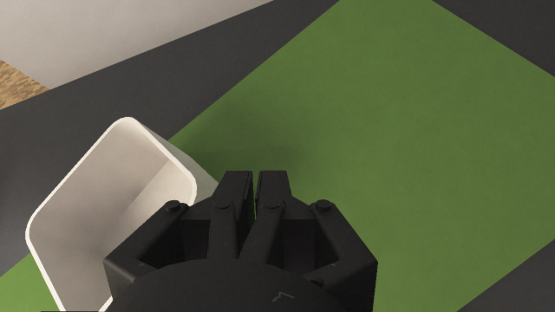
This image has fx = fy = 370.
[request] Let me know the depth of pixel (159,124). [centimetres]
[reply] The z-distance from the camera to pixel (159,124) is 41.9 centimeters.
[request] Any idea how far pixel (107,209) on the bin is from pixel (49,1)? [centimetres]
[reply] The segment joining pixel (107,209) on the bin and pixel (49,1) has a length of 54.6 centimeters.
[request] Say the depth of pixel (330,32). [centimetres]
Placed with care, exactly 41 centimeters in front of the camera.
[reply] The depth of pixel (330,32) is 41 centimeters.
